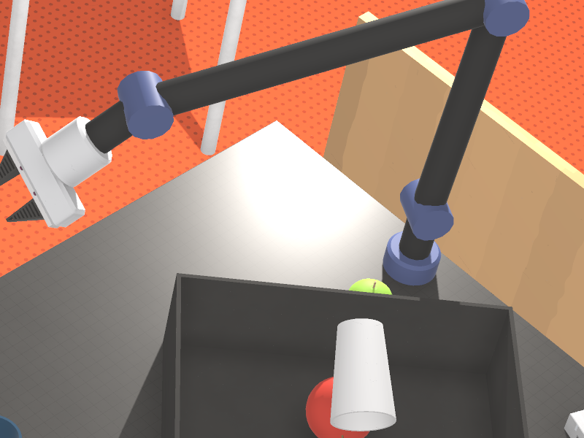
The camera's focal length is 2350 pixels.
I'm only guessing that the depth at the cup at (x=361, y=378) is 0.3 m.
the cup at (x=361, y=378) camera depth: 2.6 m
